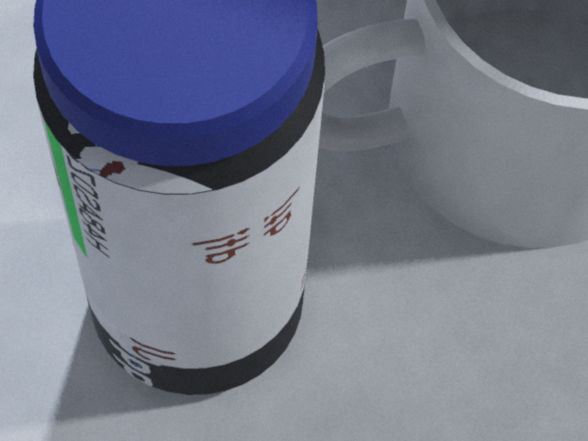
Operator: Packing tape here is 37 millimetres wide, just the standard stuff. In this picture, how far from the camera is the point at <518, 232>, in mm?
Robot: The distance from the camera to the point at <518, 232> is 408 millimetres.
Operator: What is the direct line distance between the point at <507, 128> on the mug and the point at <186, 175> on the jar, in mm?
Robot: The vector from the point at <507, 128> on the mug to the point at <186, 175> on the jar has a length of 115 millimetres.
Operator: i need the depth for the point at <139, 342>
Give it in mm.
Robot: Seen from the camera, the point at <139, 342> lies at a depth of 358 millimetres.
